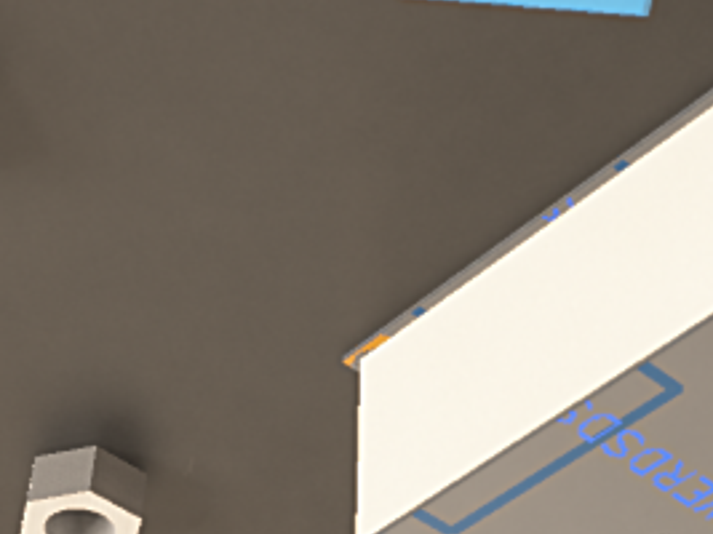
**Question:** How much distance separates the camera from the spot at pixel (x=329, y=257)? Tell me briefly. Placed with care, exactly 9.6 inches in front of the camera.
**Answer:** It's 9.6 inches, as stated.

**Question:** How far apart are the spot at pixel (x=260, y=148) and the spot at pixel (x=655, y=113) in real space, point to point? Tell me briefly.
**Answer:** 1.9 inches

